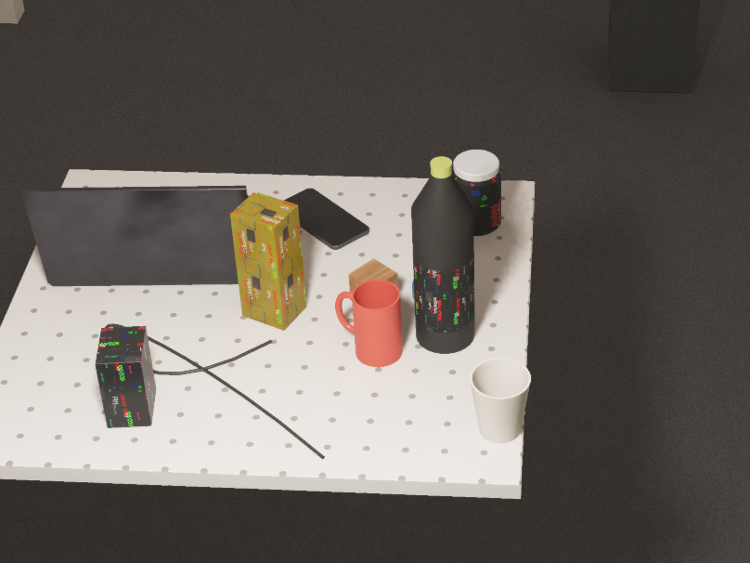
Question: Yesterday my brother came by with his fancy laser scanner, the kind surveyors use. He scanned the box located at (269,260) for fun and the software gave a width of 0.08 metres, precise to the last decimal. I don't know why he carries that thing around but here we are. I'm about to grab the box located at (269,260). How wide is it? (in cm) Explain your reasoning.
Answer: Actual size = 8.0 cm (from the question)
Answer: 8.0 cm
